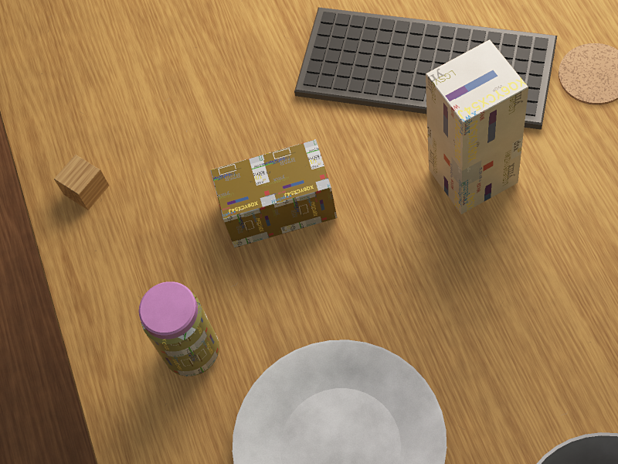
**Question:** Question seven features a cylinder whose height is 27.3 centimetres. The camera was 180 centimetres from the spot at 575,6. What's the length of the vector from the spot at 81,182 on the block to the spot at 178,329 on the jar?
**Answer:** about 36.7 centimetres

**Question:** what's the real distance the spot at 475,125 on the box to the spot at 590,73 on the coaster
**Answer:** about 37.5 centimetres

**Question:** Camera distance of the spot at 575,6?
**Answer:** 180 centimetres

